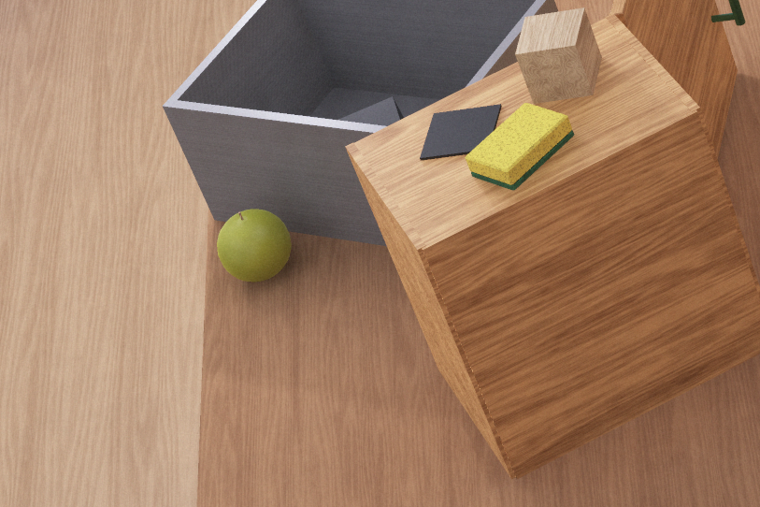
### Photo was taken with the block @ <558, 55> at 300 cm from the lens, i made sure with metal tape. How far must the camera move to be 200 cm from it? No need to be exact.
100 cm.

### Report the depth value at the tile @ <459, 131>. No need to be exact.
304 cm.

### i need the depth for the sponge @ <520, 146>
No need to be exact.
295 cm.

